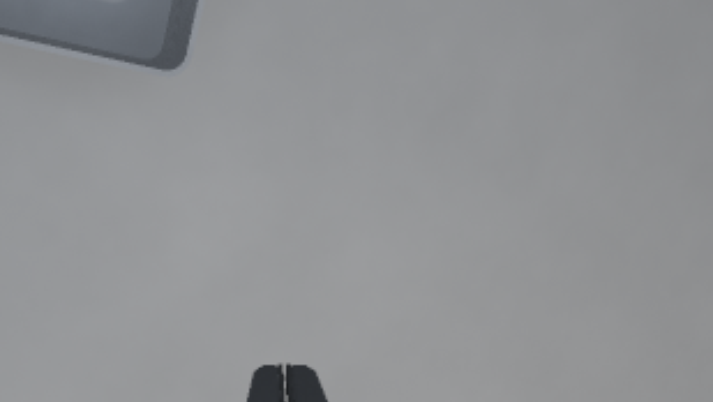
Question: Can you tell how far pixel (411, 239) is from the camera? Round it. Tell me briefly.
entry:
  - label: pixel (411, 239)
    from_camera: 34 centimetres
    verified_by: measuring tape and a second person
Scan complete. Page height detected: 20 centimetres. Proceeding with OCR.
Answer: 34 centimetres from the camera.

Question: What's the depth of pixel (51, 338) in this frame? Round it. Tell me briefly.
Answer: The camera is 27 centimetres from pixel (51, 338).

